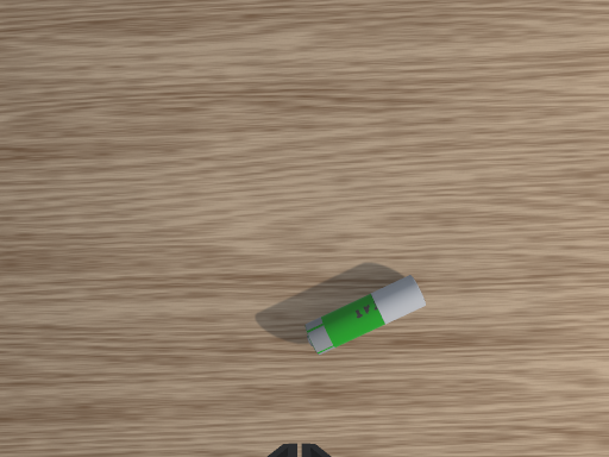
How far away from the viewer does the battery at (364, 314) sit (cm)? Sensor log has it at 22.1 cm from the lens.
22.1
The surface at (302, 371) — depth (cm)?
23.7
